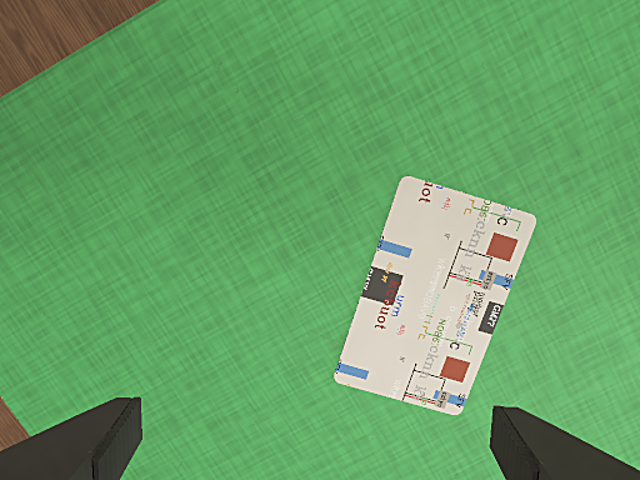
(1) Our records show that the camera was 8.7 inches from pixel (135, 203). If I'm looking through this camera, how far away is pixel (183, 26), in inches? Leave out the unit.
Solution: 8.2
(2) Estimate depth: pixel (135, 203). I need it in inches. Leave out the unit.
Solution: 8.7
